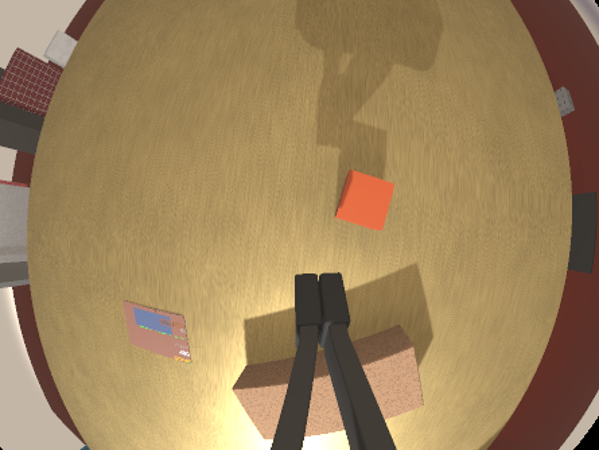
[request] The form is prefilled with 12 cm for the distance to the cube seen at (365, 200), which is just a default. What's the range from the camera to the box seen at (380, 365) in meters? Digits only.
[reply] 0.126
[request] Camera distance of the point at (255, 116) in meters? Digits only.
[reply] 0.172
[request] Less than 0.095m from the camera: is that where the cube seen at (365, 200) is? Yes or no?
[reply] no
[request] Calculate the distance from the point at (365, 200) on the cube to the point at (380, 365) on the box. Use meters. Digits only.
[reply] 0.108
